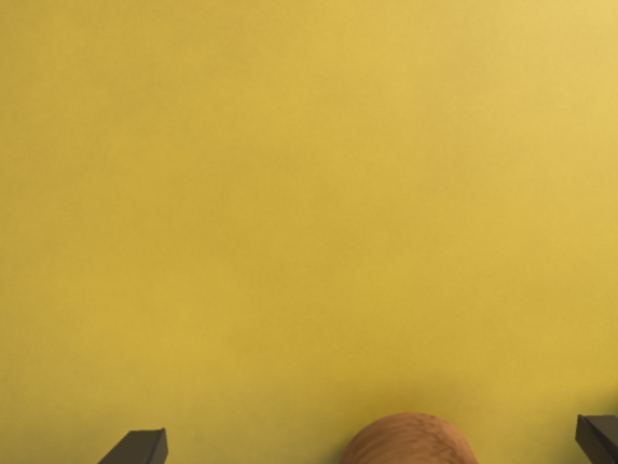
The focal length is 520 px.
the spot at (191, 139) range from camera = 12.2 cm
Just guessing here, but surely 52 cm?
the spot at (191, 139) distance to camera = 12.2 cm
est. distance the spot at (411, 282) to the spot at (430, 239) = 1.2 cm
